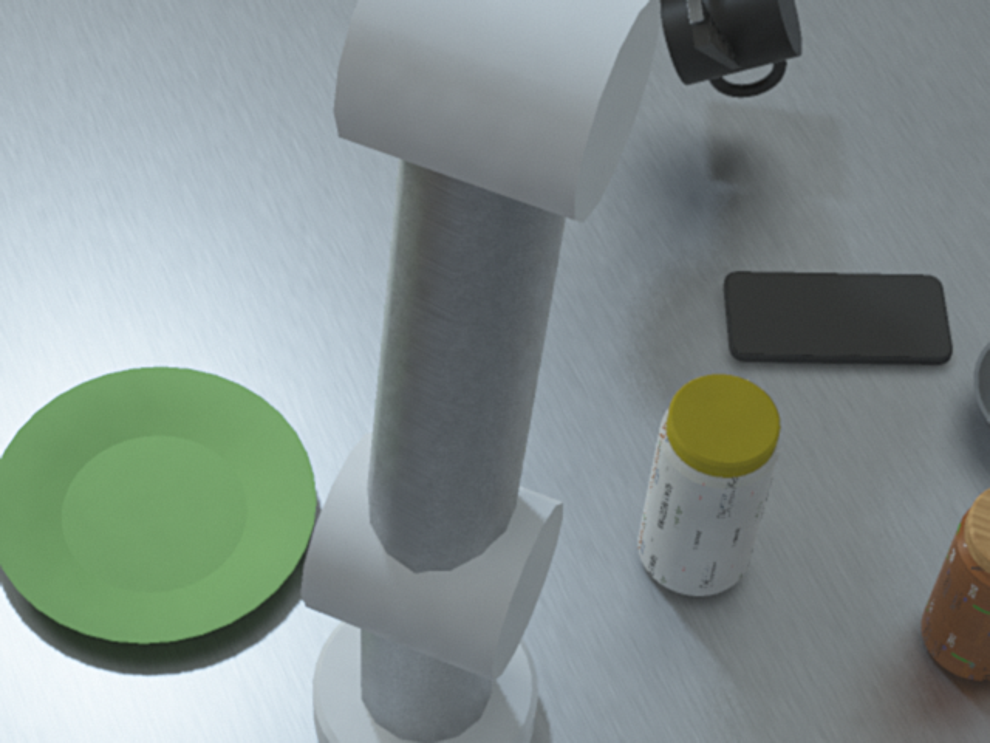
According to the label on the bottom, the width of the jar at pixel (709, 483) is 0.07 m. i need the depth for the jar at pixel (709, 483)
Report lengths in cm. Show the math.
Real size = 7.0 cm (as stated)
Opposite edges: (652, 470), (766, 499)
Size in pixels = √((766 - 652)² + (499 - 470)²) = 118 px
Focal length ≈ 2350 px
Distance from the camera = focal length × real size / size in pixels = 2350 × 7.0 / 118 = 139.4 cm
